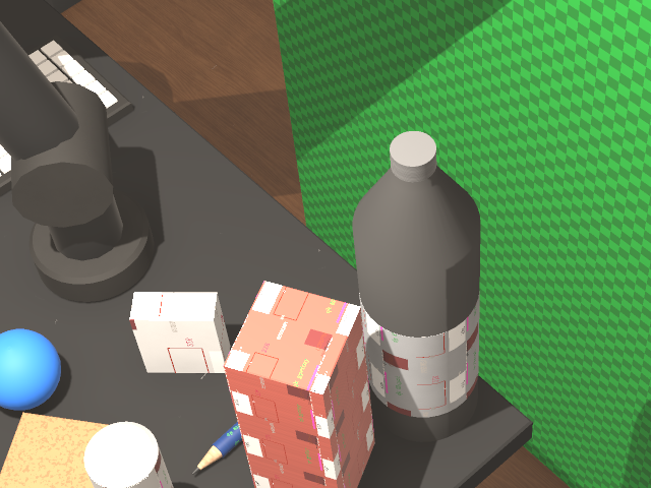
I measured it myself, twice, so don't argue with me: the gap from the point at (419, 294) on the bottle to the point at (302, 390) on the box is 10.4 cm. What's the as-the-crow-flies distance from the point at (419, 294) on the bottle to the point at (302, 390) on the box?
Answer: 10.4 cm.
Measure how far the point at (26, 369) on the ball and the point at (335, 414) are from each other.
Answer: Approximately 28.9 cm.
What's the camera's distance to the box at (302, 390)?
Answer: Approximately 94.5 cm.
